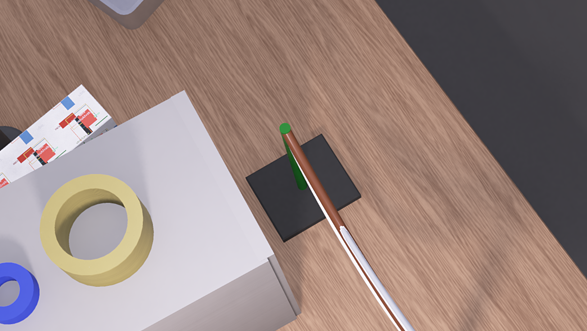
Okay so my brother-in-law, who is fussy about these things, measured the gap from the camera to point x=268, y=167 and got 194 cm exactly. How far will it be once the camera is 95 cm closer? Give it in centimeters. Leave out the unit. 99
